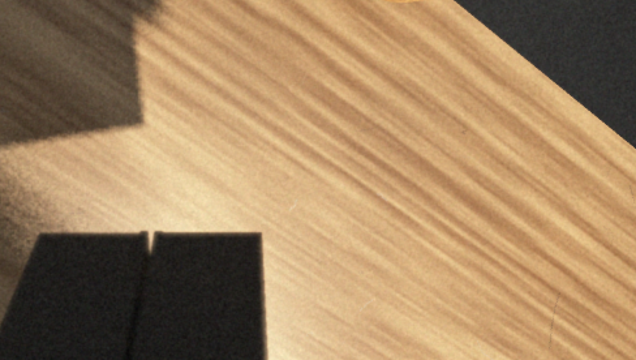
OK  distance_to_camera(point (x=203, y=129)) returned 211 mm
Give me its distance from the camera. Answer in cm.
21.1
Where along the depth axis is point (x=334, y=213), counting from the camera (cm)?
22.5
